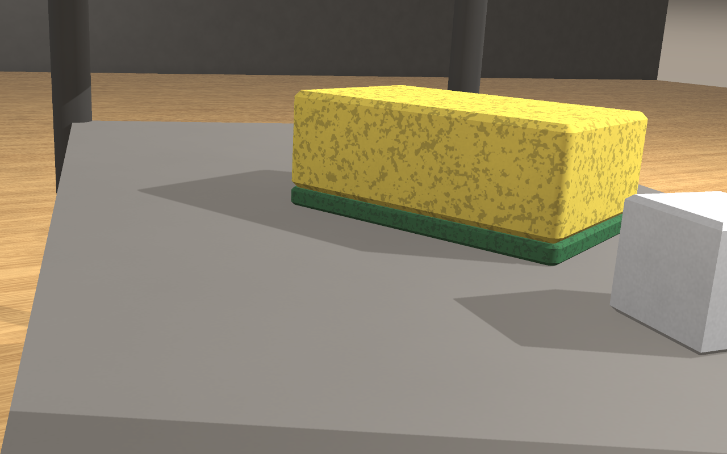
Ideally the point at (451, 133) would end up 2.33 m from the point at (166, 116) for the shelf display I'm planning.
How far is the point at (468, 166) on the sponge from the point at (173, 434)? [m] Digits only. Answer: 0.129
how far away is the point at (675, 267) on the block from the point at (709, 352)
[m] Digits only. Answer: 0.018
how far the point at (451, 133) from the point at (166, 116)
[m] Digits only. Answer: 1.914
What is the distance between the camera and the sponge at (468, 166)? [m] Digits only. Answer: 0.222
